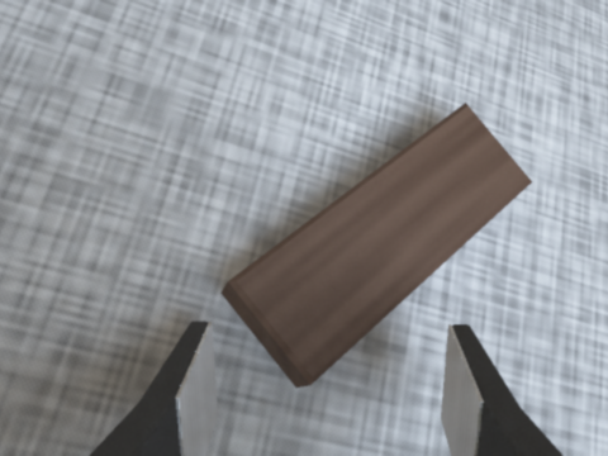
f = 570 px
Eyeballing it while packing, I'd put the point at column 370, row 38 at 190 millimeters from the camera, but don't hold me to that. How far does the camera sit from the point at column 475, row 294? About 156 millimeters.
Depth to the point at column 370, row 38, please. About 173 millimeters.
